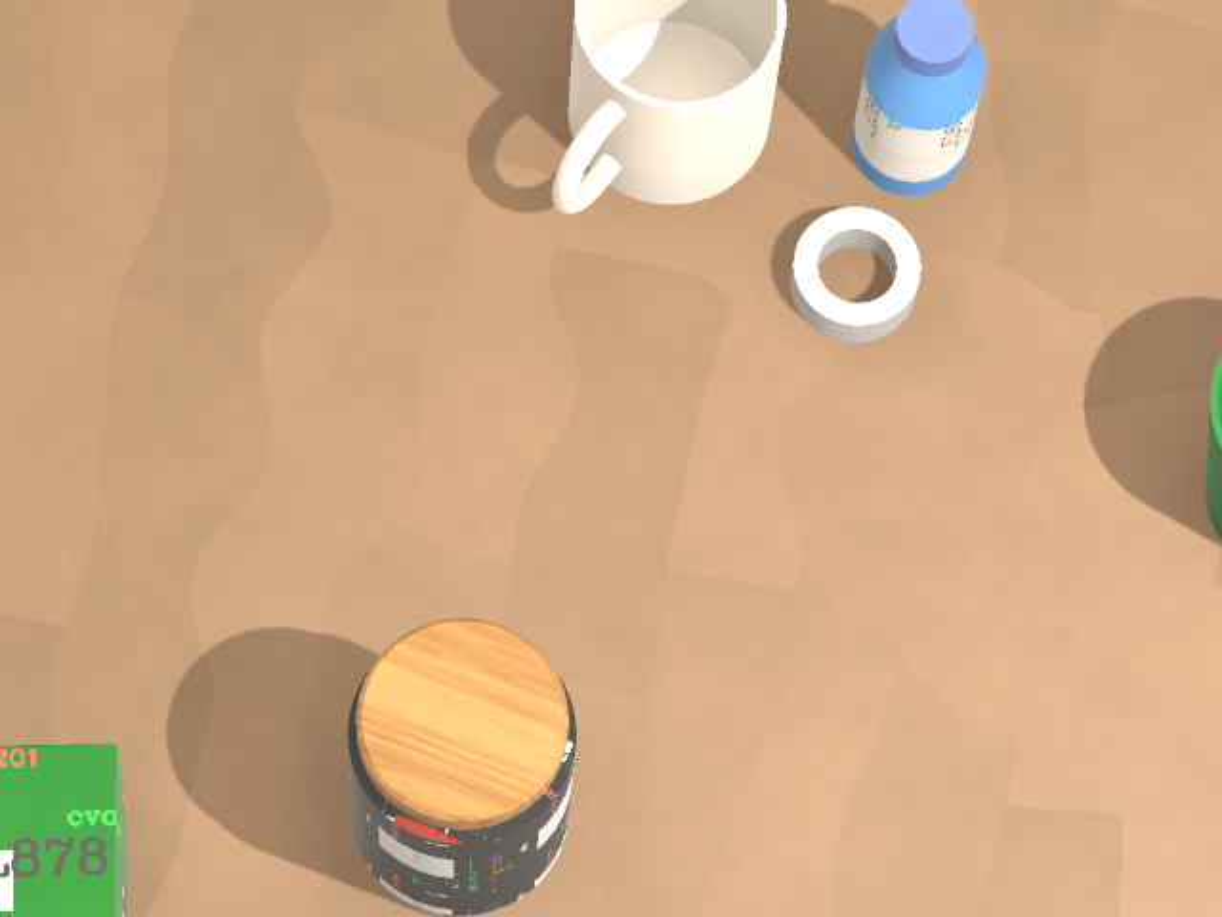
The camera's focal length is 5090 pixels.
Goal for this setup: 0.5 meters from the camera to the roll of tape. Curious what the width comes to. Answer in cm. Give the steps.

Depth ≈ 203.7 cm
Edges: (791, 274), (919, 274)
Size in pixels = 919 − 791 = 128 px
Physical size = depth × size in pixels ÷ focal length = 203.7 × 128 ÷ 5090 = 5.1 cm
